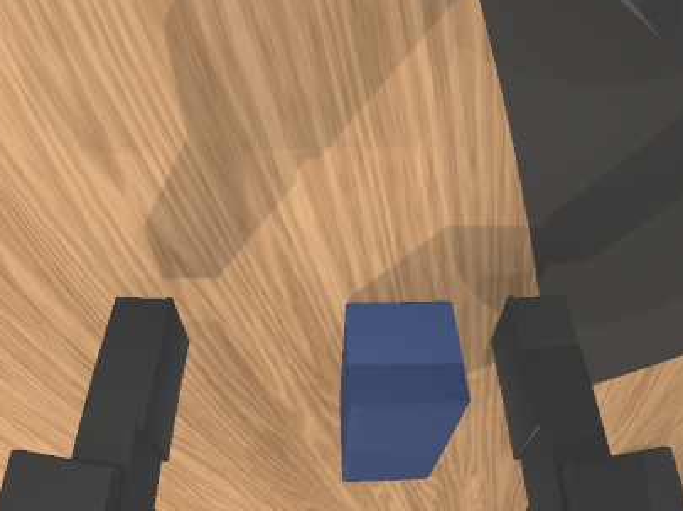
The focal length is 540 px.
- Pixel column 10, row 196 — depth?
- 11.1 cm
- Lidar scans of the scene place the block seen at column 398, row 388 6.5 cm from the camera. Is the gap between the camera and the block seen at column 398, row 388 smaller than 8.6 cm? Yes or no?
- yes
